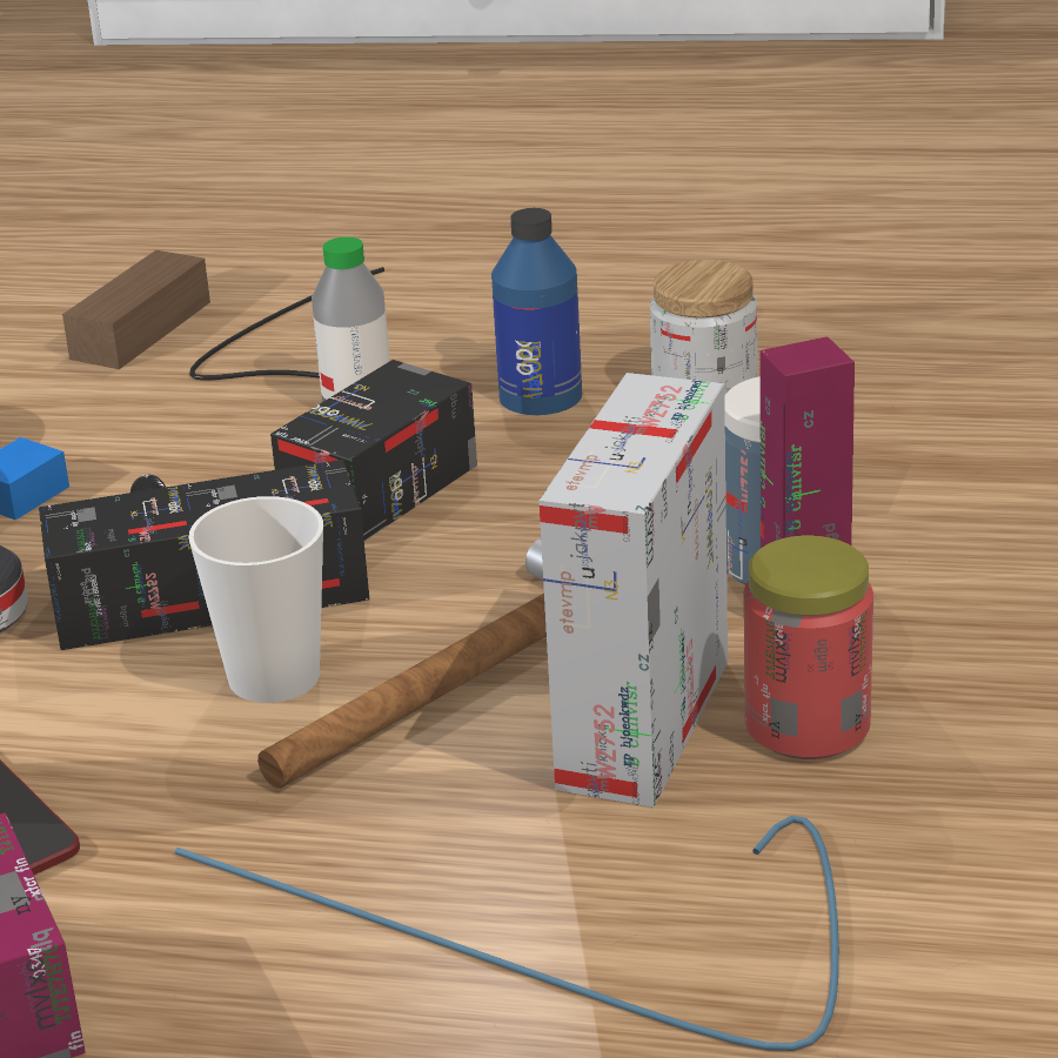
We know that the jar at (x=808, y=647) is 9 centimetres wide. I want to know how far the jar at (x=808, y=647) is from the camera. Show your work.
Actual span: about 9.0 cm (given)
Edges: (744, 647), (871, 647)
Span in the image = 871 - 744 = 127 px
Focal length: about 2460 px
Distance = focal length * actual span / span in the image = 2460 * 9.0 / 127 = 174.3 cm
